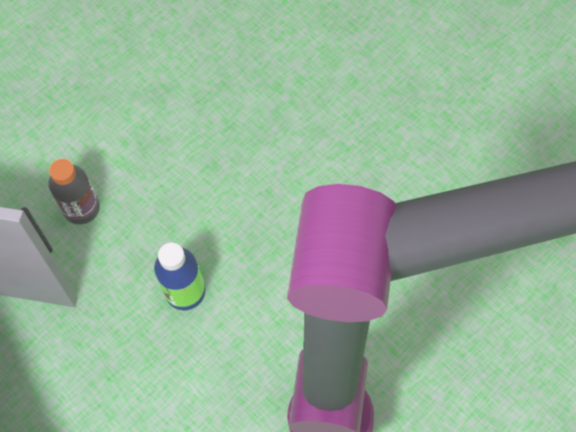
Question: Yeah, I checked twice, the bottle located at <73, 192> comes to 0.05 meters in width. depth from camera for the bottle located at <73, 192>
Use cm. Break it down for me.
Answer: True size ≈ 5.0 cm (from the question)
Edge pixels: (55, 199), (89, 182)
Size in the image = sqrt((89 - 55)^2 + (199 - 182)^2) = 38 px
Focal length ≈ 1140 px
Depth = focal length * true size / size in the image = 1140 * 5.0 / 38 = 150.0 cm
